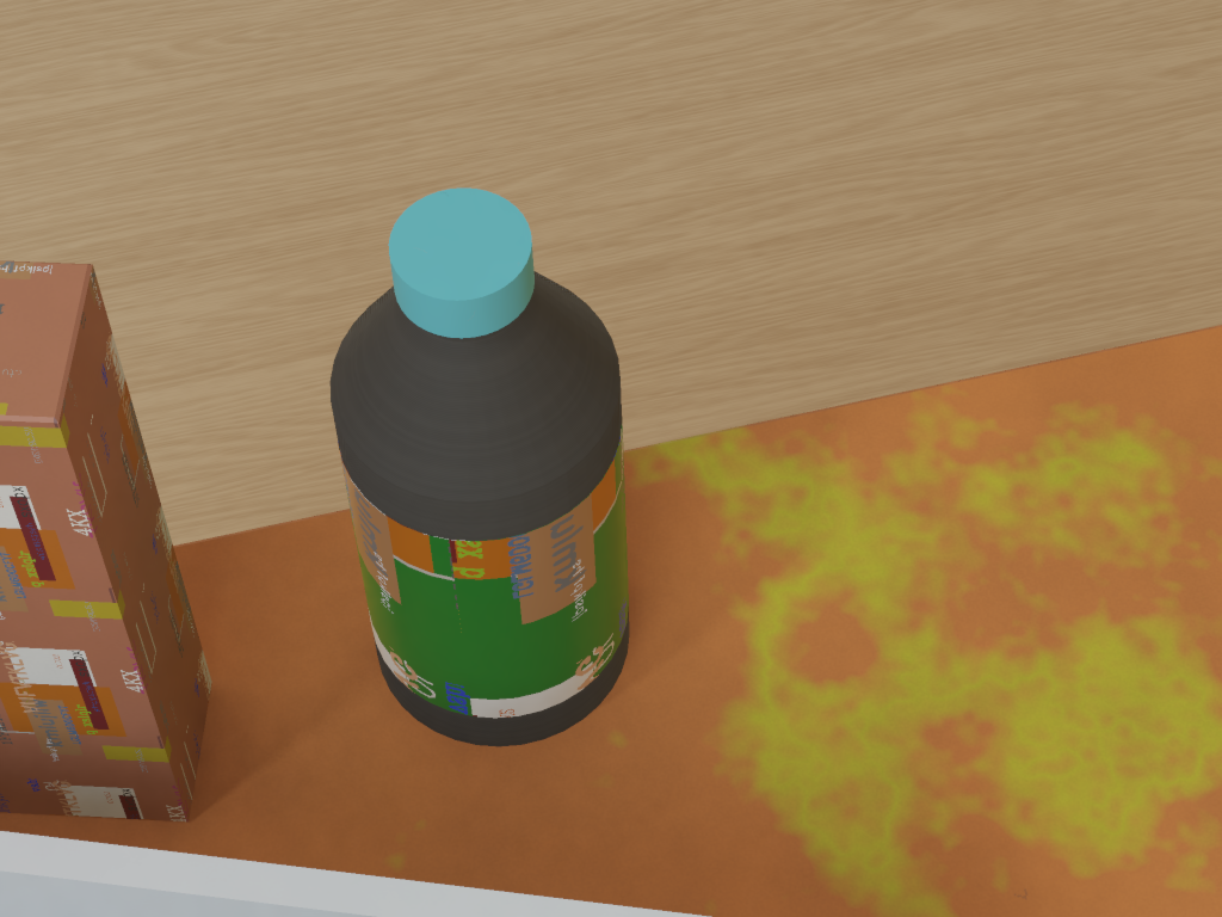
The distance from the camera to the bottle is 60.9 centimetres.
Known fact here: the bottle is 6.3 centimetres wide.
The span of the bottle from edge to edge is 6.3 centimetres.
